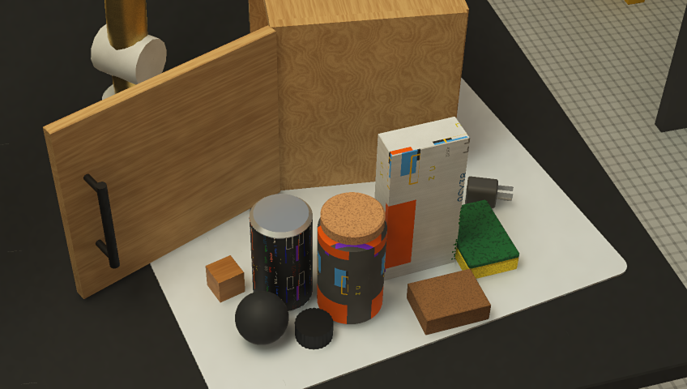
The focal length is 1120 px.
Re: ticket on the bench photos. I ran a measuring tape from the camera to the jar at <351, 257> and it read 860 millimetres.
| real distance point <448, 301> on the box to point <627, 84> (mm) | 1479 |
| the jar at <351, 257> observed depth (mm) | 860 |
